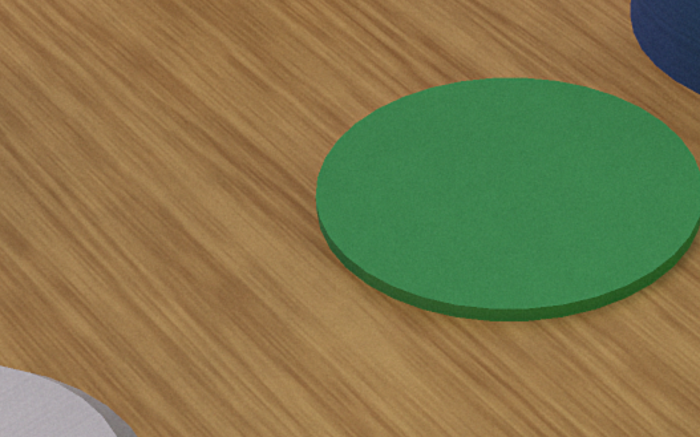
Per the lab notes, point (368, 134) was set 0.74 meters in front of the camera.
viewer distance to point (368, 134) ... 0.74 meters.
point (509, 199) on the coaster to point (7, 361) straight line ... 0.15 meters.
